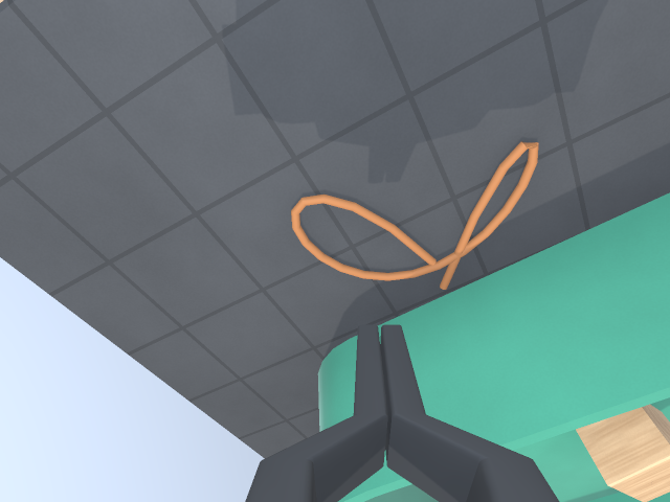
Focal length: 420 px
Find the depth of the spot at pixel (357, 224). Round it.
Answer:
I'd say 7 inches.
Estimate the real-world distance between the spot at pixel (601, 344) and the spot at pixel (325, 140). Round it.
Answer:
They're about 5 inches apart.
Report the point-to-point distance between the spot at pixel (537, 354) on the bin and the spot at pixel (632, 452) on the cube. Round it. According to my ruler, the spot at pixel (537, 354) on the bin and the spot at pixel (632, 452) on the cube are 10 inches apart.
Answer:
It comes to 10 inches.
